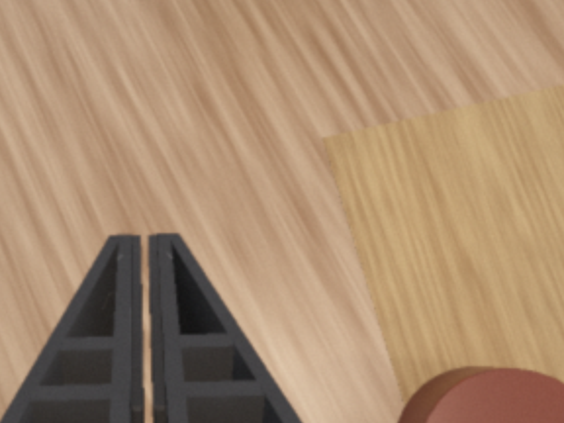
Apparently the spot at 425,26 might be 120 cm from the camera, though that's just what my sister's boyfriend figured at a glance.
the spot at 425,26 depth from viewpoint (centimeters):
25.7
